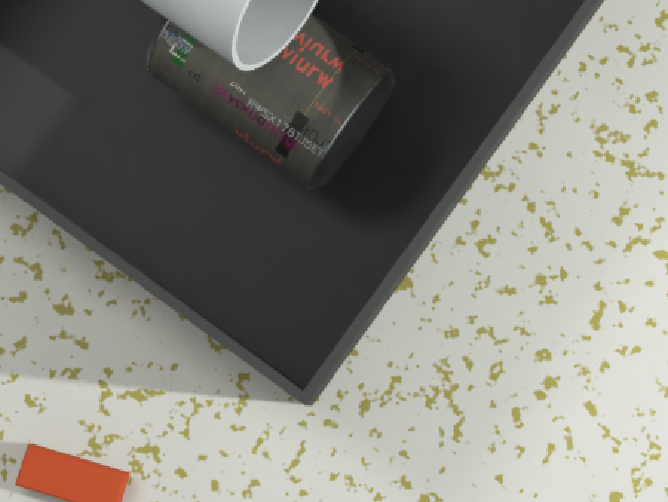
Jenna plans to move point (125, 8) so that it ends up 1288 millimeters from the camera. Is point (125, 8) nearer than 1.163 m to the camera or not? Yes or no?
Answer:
Yes
